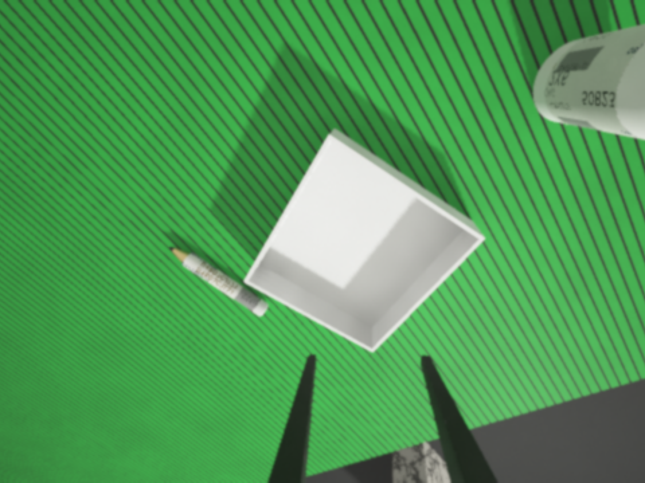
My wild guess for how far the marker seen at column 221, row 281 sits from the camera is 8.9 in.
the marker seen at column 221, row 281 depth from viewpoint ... 10.7 in
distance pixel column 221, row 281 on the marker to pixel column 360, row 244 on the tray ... 4.9 in
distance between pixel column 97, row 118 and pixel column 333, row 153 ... 6.9 in
